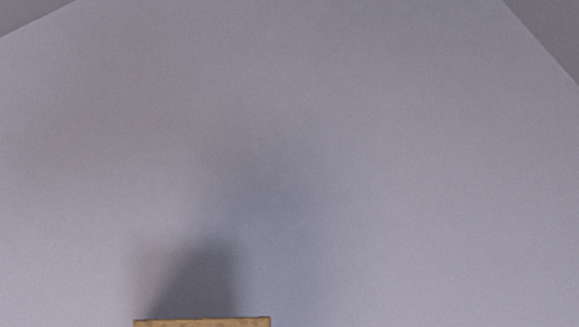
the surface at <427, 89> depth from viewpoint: 335 millimeters.
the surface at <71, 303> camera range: 245 millimeters.
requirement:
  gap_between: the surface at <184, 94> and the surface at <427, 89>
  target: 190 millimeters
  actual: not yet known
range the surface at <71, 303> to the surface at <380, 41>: 216 millimeters.
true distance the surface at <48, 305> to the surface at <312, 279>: 123 millimeters.
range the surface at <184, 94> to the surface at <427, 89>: 133 millimeters.
